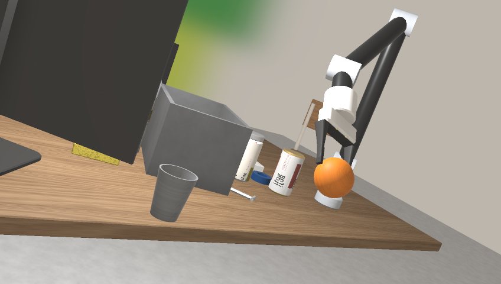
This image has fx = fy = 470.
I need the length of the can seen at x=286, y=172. 129 mm
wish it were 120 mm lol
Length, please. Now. 129 mm
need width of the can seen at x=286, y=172 65 mm
